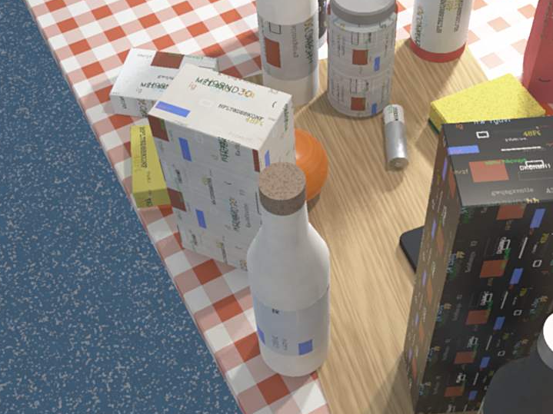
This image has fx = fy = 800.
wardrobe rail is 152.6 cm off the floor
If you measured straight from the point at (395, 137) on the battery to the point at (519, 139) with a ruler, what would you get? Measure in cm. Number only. 35.6
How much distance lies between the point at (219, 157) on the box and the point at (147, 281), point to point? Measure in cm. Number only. 124.1
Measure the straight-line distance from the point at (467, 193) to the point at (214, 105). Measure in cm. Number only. 24.7
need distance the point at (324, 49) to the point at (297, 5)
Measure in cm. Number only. 16.5
